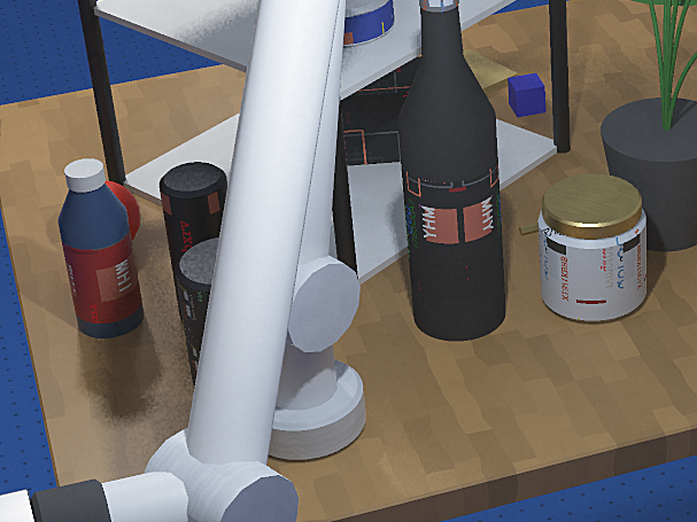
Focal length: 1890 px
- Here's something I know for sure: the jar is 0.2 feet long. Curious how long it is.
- 0.2 feet
